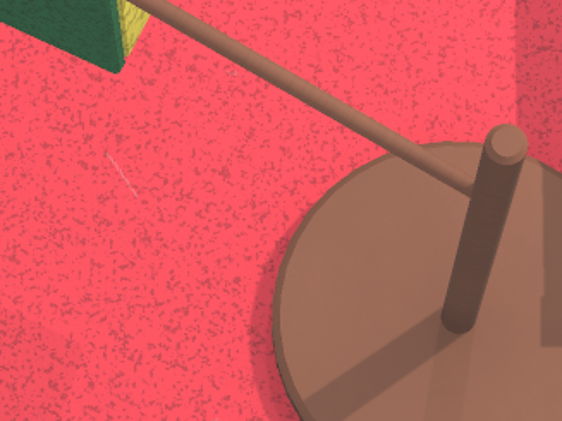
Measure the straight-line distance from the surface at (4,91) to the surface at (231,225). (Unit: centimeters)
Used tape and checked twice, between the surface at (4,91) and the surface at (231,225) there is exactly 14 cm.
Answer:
14 cm
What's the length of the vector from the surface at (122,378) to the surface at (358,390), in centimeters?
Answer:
about 12 cm
